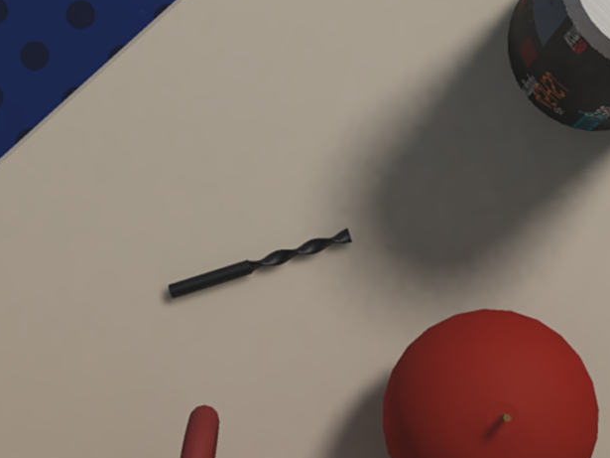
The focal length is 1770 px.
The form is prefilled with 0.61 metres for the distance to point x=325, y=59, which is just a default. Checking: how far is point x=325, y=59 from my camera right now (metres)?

0.664

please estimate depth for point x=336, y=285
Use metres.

0.655

